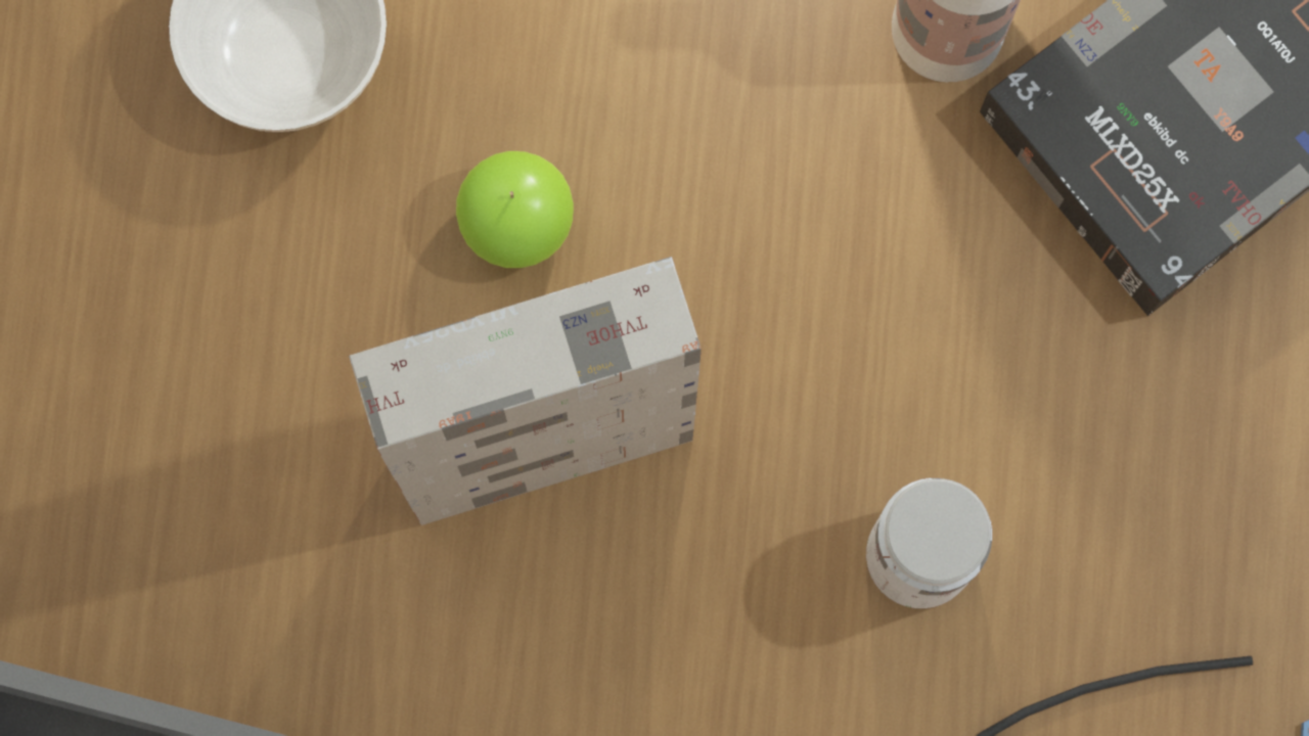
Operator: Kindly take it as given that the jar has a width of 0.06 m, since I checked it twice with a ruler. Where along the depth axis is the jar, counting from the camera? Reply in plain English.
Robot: Depth: 1.57 m.
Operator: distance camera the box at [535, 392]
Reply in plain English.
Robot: That's 1.41 m.
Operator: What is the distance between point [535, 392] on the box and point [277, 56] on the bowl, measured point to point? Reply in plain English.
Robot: It comes to 0.41 m.
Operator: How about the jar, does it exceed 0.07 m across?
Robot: no
